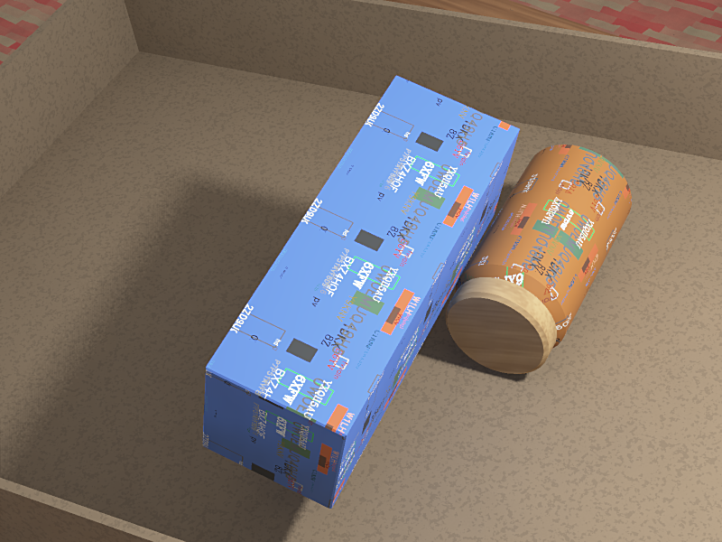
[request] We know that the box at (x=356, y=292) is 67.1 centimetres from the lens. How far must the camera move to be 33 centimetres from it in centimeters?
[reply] Going by the figure you gave, it's 34.1 centimetres.
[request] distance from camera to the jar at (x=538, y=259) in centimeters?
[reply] The jar at (x=538, y=259) has a depth from the camera of 74.9 centimetres.
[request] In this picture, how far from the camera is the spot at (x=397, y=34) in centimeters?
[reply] The spot at (x=397, y=34) has a depth from the camera of 92.3 centimetres.
